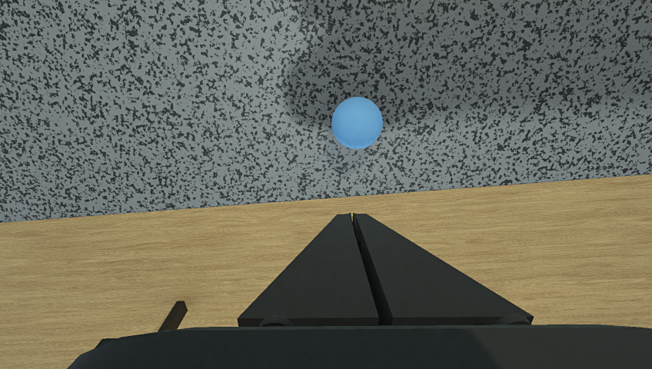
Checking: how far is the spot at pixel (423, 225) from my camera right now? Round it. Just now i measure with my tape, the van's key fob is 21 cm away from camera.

126 cm

